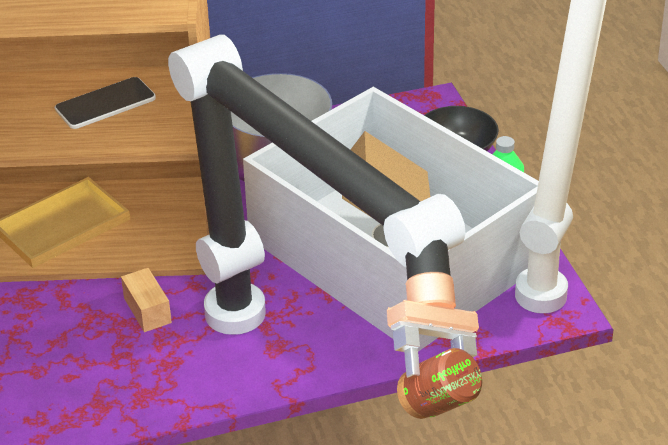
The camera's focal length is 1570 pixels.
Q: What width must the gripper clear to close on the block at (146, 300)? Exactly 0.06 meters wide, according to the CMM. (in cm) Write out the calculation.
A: Physical size = 6.0 cm (your figure)
There's nothing to calculate: the width is 6.0 cm.
